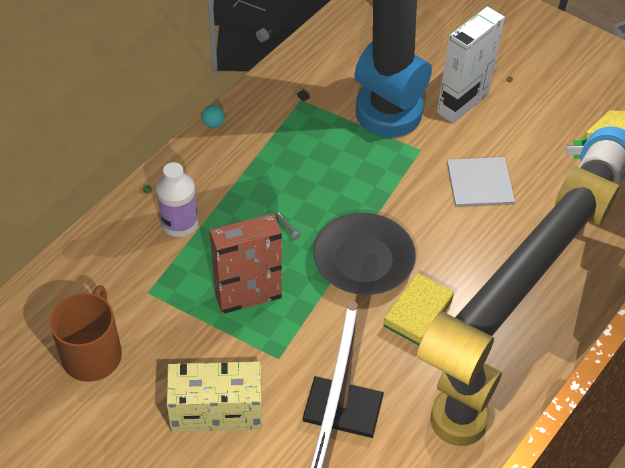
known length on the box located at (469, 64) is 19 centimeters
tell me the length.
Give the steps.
Actual size = 19.0 cm, as given
So the length is 19.0 cm.
